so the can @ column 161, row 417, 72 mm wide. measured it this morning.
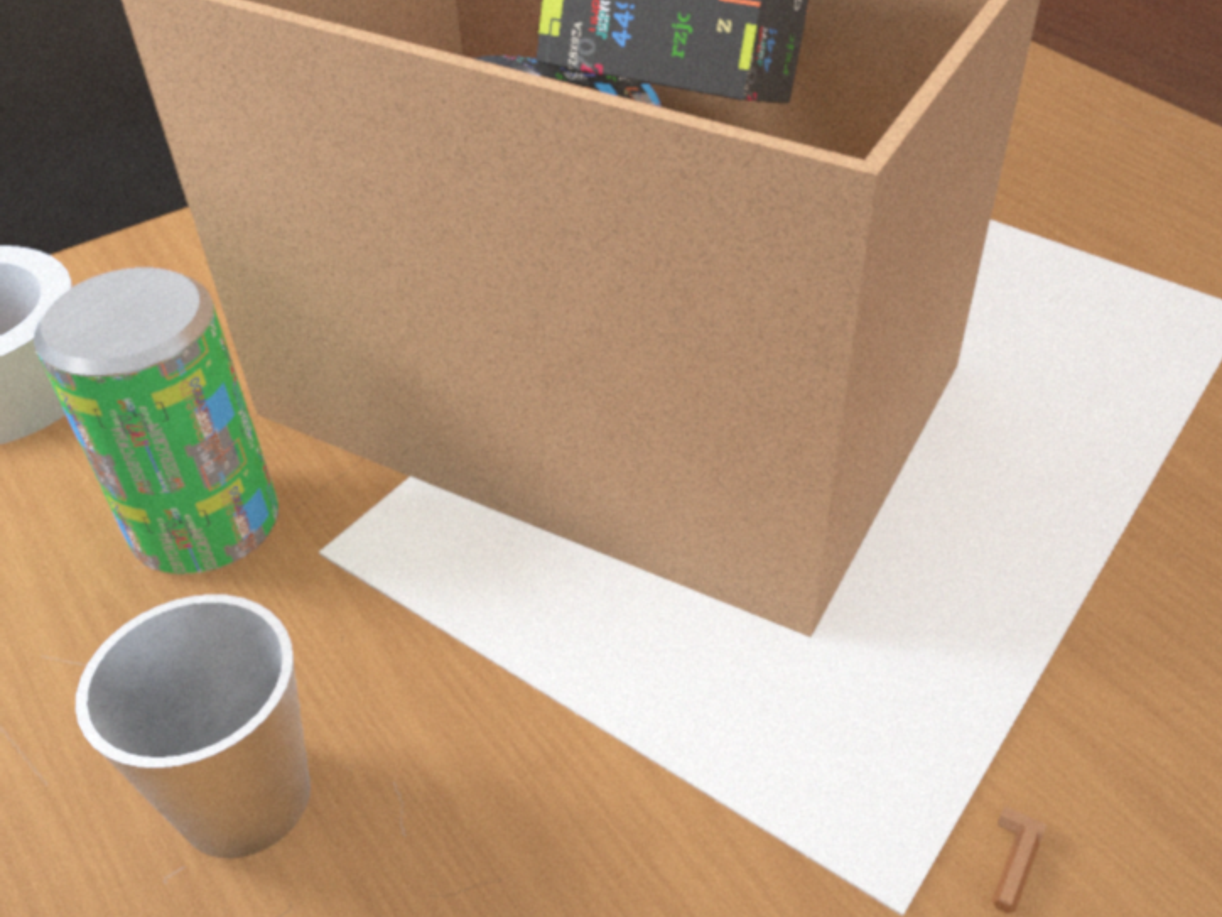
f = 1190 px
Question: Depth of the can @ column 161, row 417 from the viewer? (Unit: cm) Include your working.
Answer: Actual span: about 7.2 cm (your figure)
Endpoints: (86, 456), (238, 384)
Apparent span = sqrt((238 - 86)^2 + (456 - 384)^2) = 168 px
Distance from the camera = focal length * actual span / apparent span = 1190 * 7.2 / 168 = 51.0 cm
